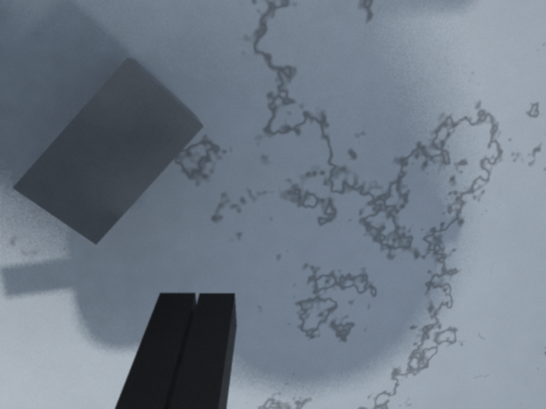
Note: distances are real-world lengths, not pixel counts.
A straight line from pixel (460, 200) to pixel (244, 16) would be 4 inches long.
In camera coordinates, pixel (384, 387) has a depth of 7 inches.
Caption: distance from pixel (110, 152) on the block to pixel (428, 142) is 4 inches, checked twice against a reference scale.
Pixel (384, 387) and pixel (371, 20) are 5 inches apart.
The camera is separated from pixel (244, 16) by 5 inches.
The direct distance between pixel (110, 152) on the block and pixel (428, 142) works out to 4 inches.
